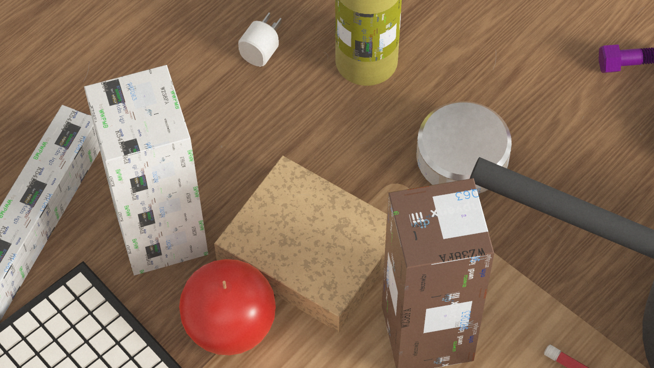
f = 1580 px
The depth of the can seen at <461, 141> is 1424 millimetres.
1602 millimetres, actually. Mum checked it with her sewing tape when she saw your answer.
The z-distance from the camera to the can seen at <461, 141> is 1602 millimetres.
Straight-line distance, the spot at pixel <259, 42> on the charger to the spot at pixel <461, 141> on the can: 241 millimetres.
